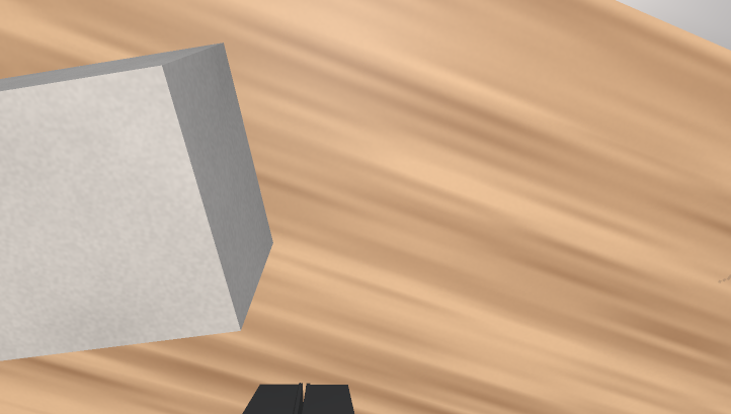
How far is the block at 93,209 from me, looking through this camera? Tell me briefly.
Somewhere near 6.9 centimetres.

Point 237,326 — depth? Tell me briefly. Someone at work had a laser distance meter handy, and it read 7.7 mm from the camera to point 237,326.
About 7.7 centimetres, going by the photo. Is 7.7 mm a typo?

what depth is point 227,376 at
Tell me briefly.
About 11.8 centimetres from the camera.

